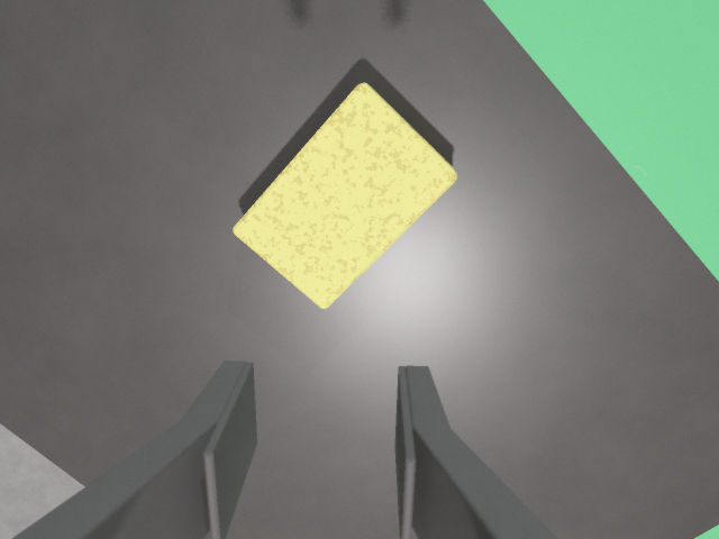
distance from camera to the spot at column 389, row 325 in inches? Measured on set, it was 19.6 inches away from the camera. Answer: 19.6
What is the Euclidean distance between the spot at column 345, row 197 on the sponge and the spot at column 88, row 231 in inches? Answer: 9.6
